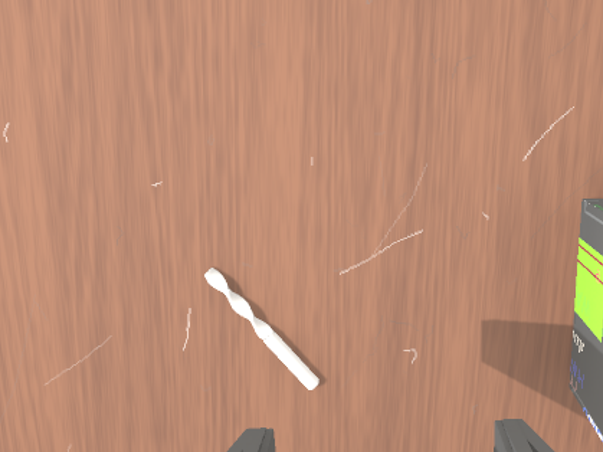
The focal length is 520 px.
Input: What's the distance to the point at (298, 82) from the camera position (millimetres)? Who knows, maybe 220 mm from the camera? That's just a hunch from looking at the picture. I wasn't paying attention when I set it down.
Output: 166
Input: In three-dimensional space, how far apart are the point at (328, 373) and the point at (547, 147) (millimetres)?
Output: 109
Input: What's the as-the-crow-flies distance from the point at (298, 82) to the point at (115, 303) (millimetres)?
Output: 101
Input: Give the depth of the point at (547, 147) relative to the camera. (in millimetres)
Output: 159
